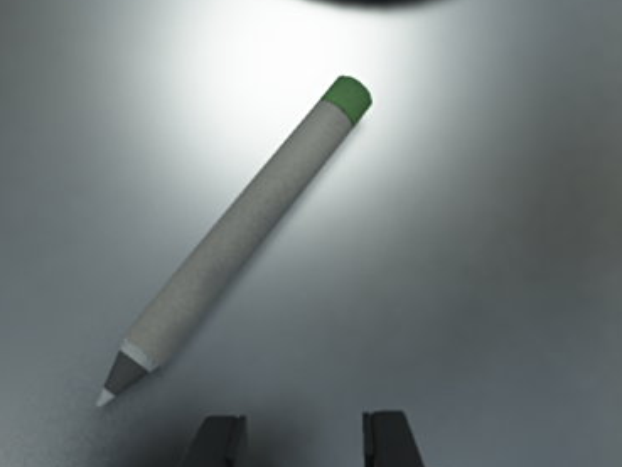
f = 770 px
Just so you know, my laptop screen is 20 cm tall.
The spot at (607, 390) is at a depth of 25.2 cm.
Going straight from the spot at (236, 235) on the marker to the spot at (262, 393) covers 4.8 cm.
